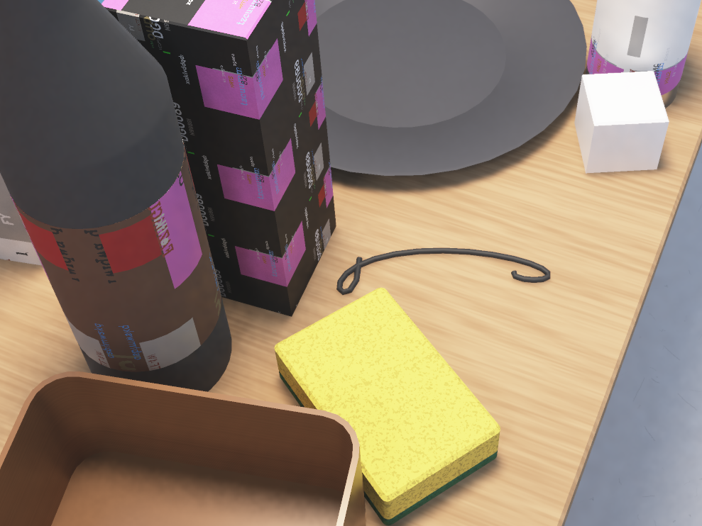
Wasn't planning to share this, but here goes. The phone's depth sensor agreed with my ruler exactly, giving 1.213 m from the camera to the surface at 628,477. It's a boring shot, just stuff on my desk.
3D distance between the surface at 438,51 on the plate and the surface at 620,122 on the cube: 0.156 m.
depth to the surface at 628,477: 1.213 m.
